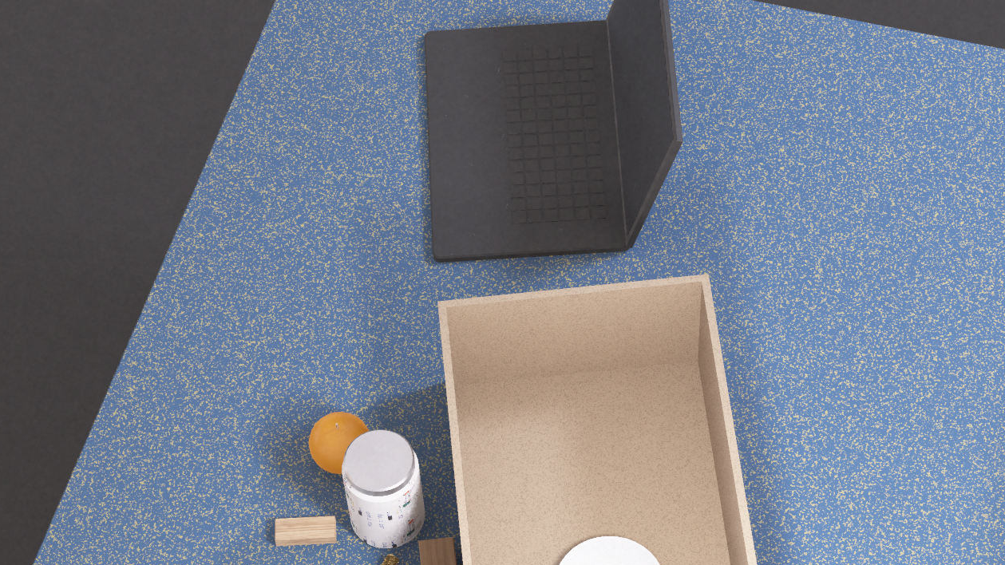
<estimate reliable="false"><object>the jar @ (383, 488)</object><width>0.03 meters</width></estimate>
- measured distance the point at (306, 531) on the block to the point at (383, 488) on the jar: 0.15 meters
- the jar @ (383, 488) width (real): 0.08 meters
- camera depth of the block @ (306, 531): 2.86 meters
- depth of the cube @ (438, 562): 2.81 meters
